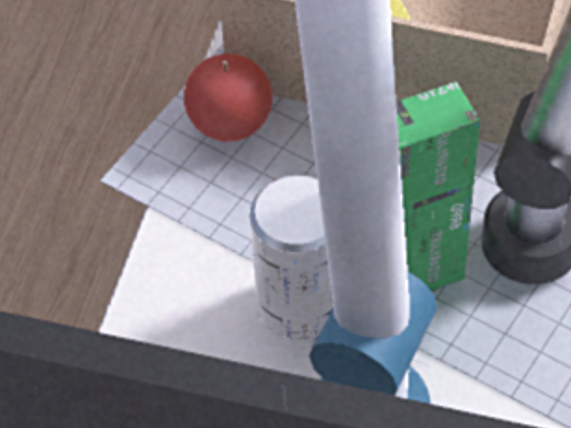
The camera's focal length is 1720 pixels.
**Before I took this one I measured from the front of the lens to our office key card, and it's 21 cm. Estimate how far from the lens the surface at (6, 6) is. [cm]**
I'd say 267.9 cm.

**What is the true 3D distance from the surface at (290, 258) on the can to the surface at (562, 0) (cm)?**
Roughly 31 cm in a straight line.

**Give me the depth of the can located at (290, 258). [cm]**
I'd say 119 cm.

